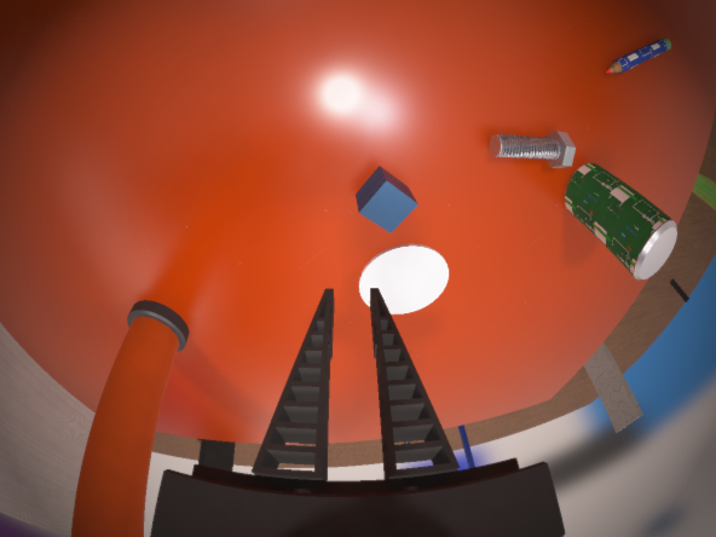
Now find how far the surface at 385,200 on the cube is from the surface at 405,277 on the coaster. around 11.4 centimetres
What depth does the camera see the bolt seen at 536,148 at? around 19.6 centimetres
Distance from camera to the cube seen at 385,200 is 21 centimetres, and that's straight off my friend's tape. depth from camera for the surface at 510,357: around 46.3 centimetres
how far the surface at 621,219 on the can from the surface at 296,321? around 35.9 centimetres
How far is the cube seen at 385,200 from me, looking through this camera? 21 centimetres
